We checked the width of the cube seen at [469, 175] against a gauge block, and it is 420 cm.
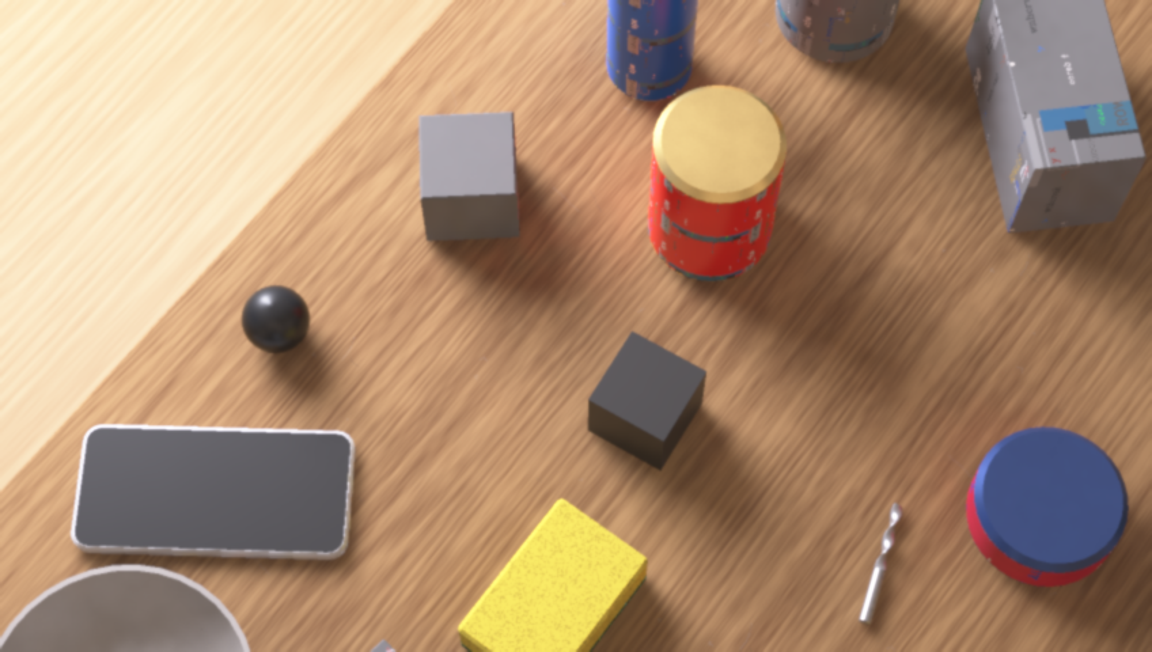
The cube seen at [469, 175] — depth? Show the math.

420 cm can't be right, so I'll go by the picture.
Actual size ≈ 5.6 cm
Edges: (420, 178), (517, 174)
Size in pixels = √((517 - 420)² + (178 - 174)²) = 97 px
Focal length ≈ 2110 px
Depth = focal length · actual size / size in pixels = 2110 · 5.6 / 97 = 121.8 cm
